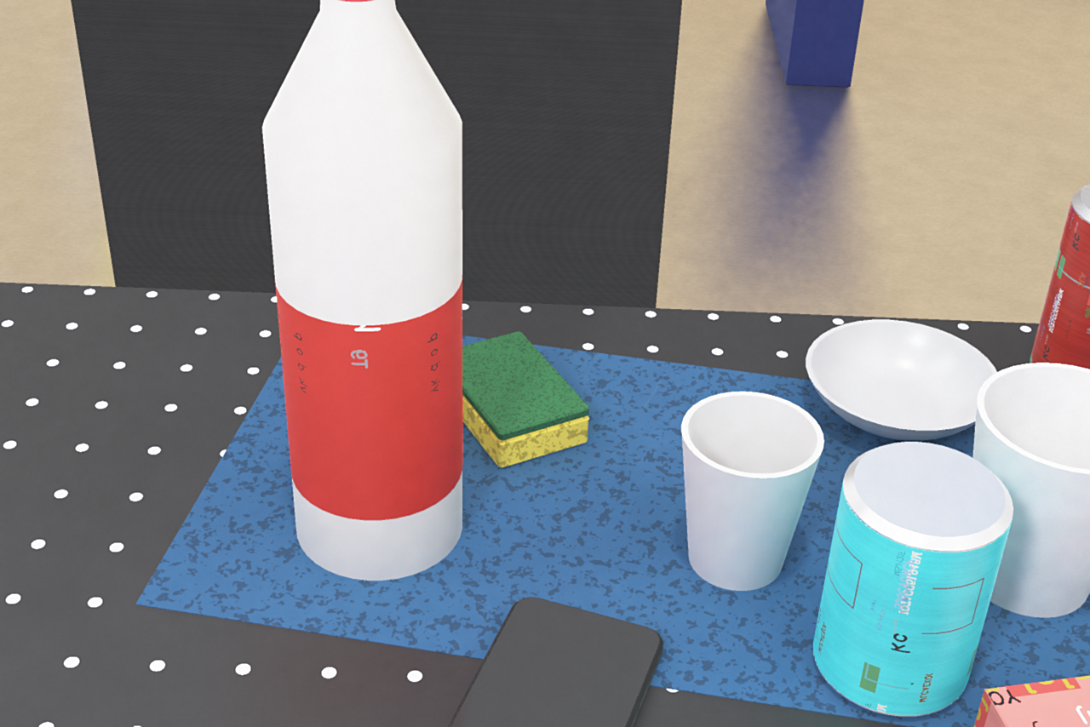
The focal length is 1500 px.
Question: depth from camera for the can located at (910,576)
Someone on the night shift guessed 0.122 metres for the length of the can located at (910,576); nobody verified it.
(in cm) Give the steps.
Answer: Actual span ≈ 12.6 cm
Edge pixels: (871, 709), (942, 446)
Span in pixels = √((942 − 871)² + (709 − 446)²) = 272 px
Depth = focal length × actual span / span in pixels = 1500 × 12.6 / 272 = 69.5 cm
